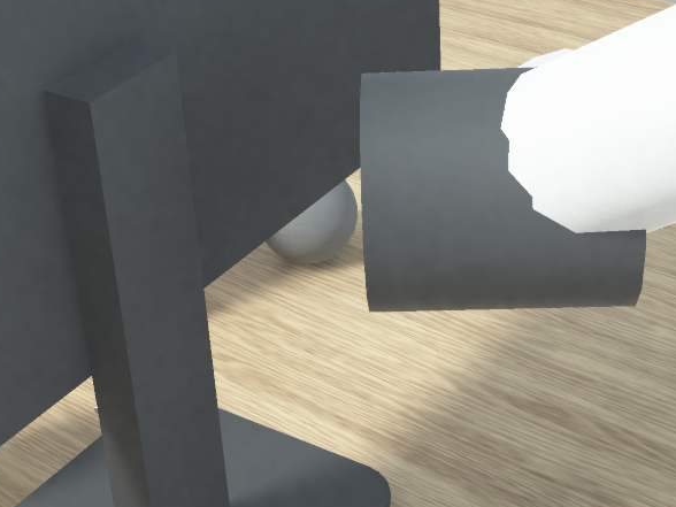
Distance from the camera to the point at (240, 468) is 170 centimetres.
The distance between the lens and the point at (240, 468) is 170 centimetres.
